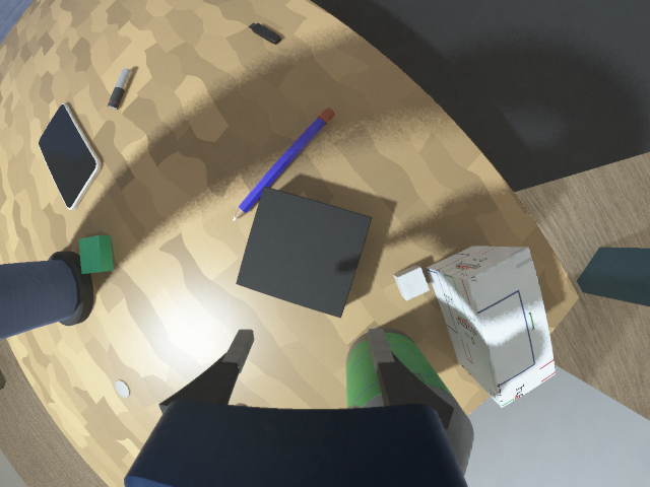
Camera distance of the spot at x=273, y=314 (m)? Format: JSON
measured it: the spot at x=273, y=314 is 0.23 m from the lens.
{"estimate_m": 0.23}
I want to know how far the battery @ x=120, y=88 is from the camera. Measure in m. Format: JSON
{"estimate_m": 0.228}
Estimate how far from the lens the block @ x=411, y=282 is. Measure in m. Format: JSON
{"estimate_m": 0.206}
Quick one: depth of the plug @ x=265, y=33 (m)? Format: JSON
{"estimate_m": 0.223}
